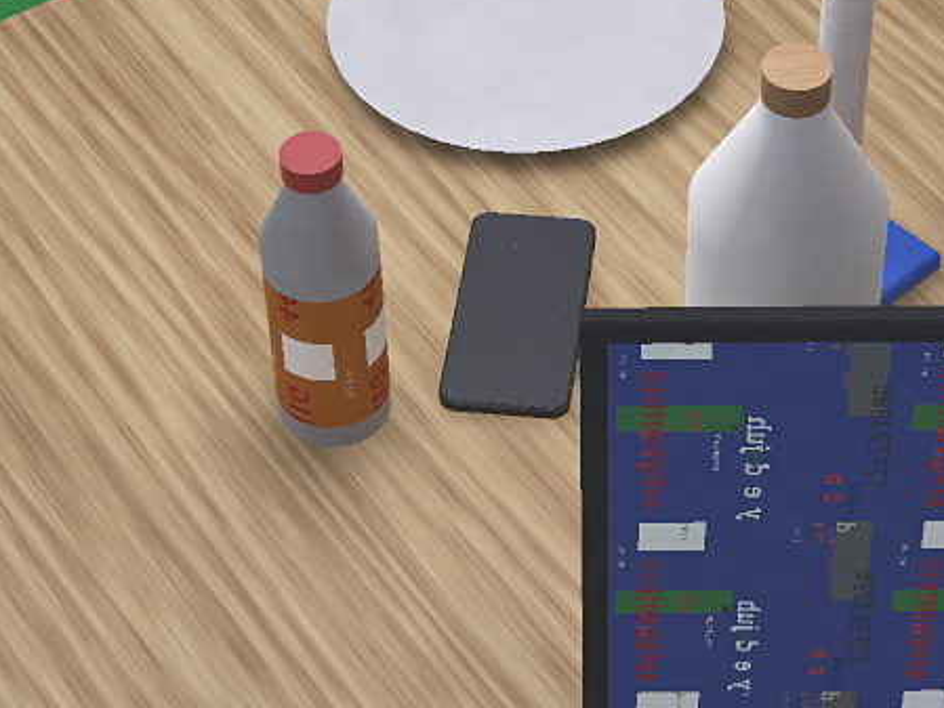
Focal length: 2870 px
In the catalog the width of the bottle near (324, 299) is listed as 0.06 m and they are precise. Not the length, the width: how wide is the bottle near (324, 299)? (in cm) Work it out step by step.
Real size ~ 6.0 cm (from the question)
So the width is 6.0 cm.
